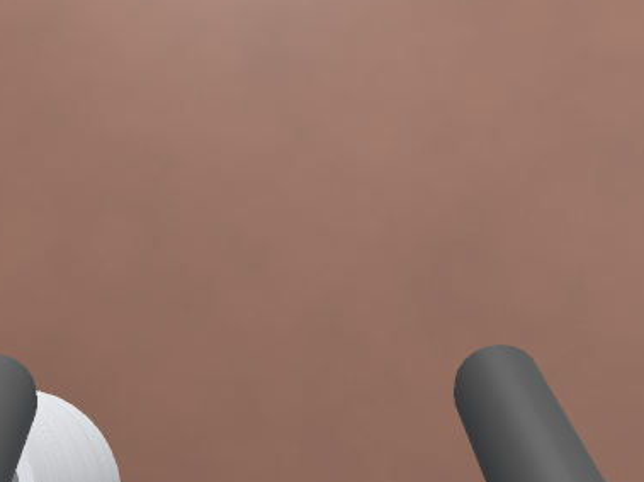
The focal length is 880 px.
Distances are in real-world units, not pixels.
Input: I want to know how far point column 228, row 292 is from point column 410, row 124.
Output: 8.3 cm.
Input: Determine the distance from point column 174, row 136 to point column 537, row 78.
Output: 12.4 cm.
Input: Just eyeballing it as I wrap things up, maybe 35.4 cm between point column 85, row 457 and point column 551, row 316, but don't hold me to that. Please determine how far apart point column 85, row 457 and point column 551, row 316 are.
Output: 14.7 cm.
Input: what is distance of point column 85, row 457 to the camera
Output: 23 cm.
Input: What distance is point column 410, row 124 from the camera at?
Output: 29.8 cm.
